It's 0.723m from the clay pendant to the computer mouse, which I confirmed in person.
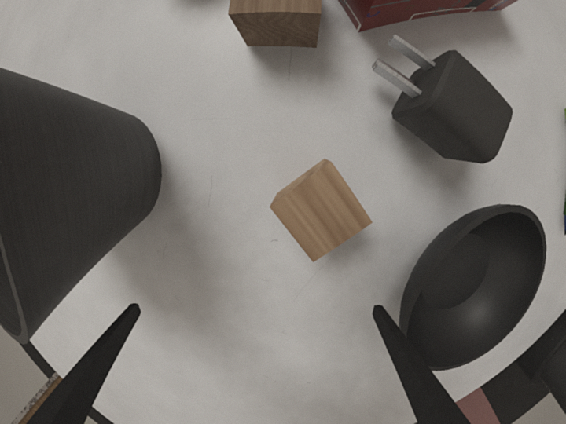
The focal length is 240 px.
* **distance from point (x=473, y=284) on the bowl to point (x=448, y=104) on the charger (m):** 0.104
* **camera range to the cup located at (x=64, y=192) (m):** 0.041
